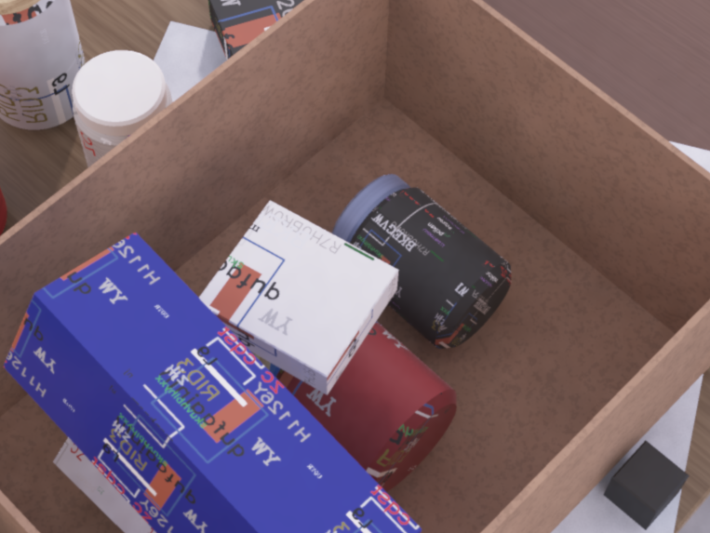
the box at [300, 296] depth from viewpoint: 0.792 meters
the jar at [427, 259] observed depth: 0.882 meters
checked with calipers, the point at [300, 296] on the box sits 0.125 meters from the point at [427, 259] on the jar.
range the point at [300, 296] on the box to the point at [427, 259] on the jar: 0.125 meters
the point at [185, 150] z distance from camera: 0.9 meters
